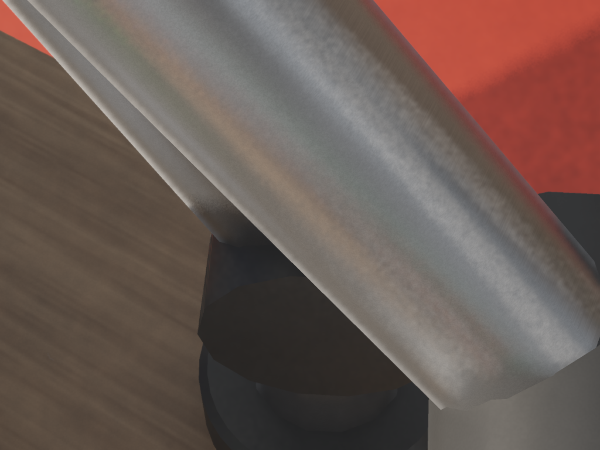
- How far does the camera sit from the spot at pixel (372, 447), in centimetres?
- around 52.5 cm
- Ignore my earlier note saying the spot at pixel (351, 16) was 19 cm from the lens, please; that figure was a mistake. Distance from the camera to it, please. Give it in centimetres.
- around 31.7 cm
